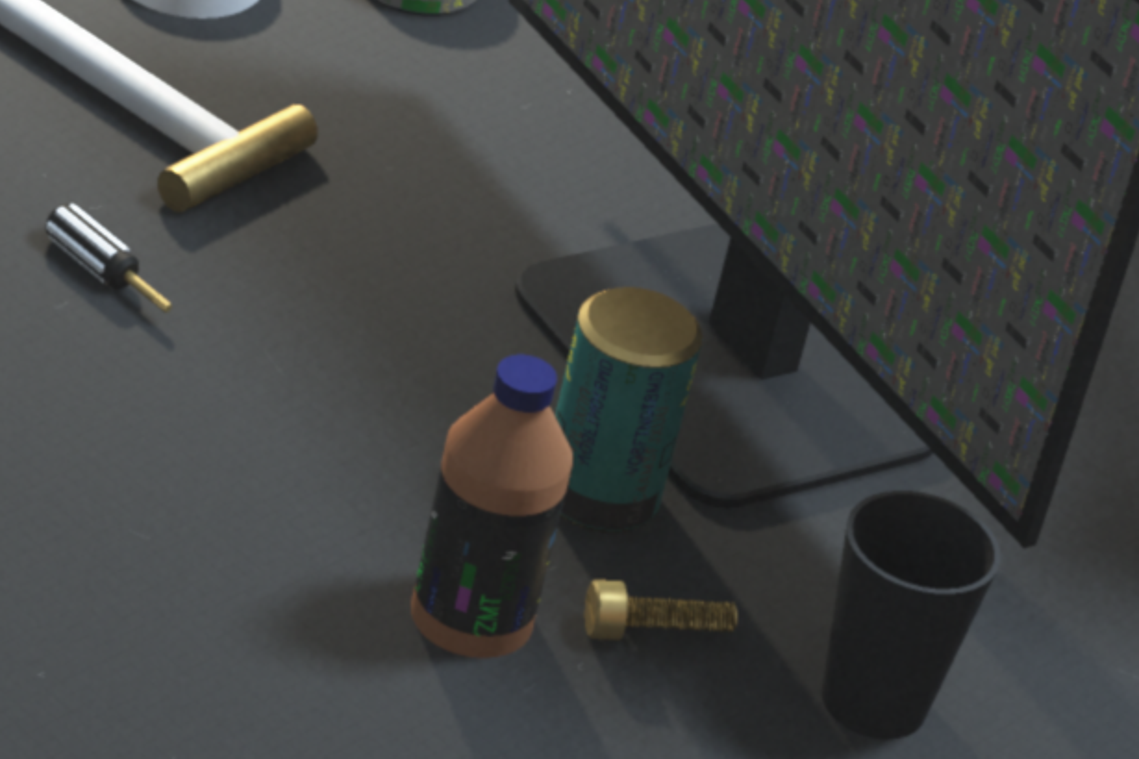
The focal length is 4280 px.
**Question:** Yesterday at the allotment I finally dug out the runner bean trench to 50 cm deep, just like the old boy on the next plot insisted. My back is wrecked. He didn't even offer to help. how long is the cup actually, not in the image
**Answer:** 13 cm

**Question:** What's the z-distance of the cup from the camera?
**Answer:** 213 cm

